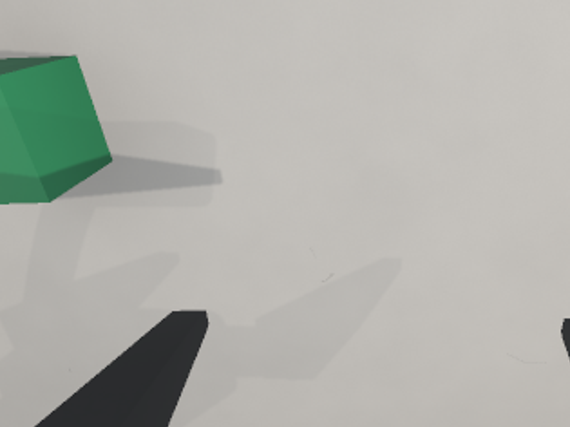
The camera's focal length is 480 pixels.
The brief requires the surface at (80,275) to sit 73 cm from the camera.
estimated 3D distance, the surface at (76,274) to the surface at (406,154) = 14 cm
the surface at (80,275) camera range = 21 cm
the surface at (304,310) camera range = 20 cm
